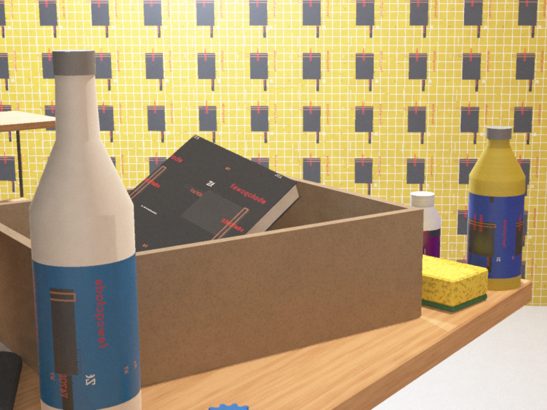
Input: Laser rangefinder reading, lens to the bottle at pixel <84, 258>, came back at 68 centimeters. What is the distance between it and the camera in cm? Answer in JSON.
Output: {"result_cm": 68}
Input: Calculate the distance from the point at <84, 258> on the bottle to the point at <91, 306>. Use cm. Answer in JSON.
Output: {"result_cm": 3.7}
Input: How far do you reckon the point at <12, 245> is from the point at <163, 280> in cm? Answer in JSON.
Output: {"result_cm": 16.1}
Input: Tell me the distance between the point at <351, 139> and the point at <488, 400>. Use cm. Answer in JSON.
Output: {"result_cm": 129.9}
